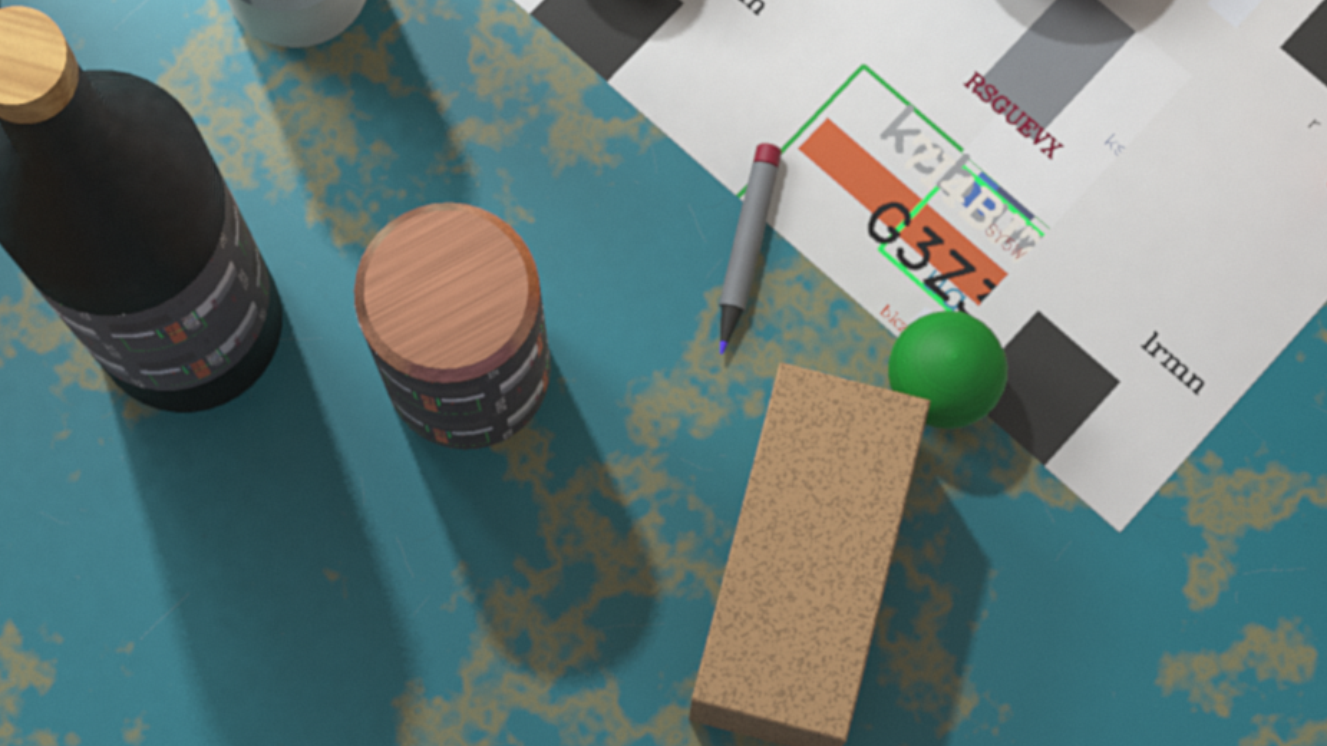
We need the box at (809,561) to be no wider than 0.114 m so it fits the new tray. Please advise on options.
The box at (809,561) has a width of 0.057 m.
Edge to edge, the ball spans 0.045 m.
